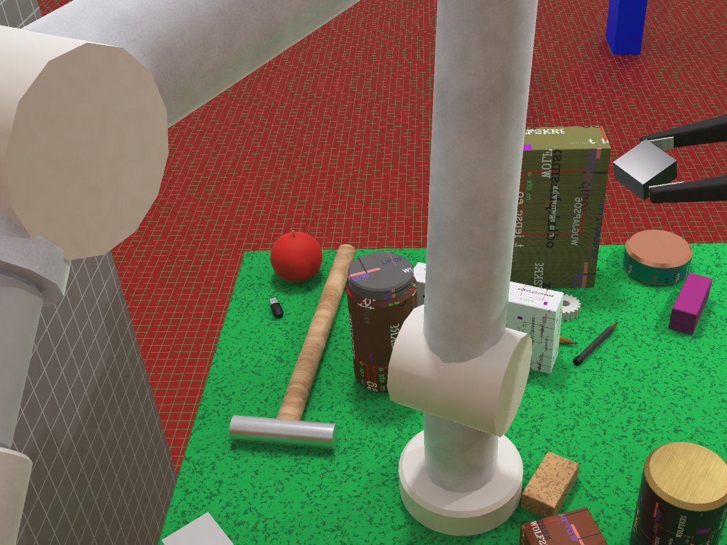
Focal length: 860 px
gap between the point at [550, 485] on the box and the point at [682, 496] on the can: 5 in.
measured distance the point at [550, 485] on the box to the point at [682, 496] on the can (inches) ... 5
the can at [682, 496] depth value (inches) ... 22
